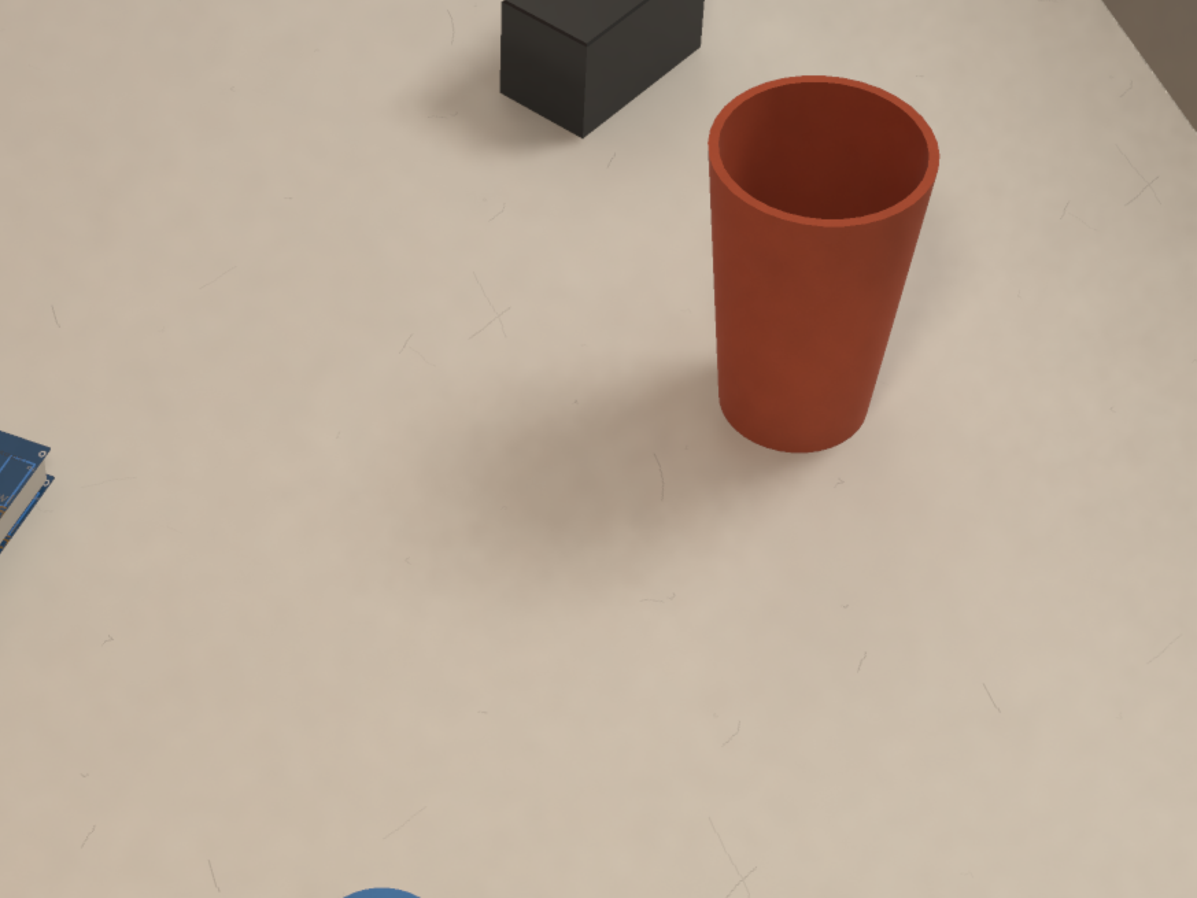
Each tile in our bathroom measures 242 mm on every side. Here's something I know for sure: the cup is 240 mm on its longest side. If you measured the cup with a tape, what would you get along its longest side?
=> 240 mm.
